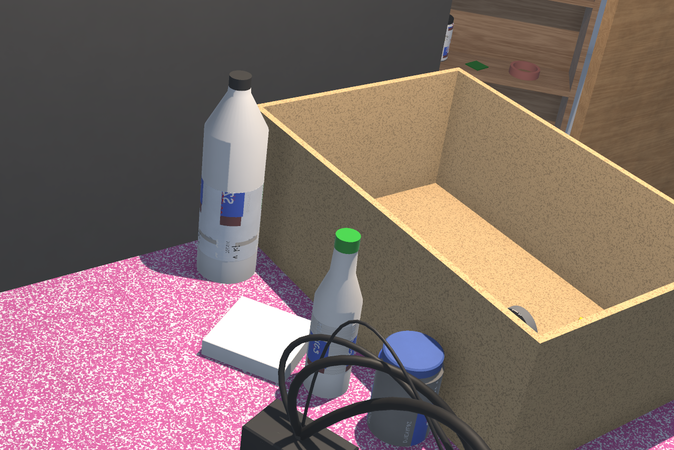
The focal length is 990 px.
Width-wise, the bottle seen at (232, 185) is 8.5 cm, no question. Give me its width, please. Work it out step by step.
Physical span = 8.5 cm (given)
Answer: 8.5 cm
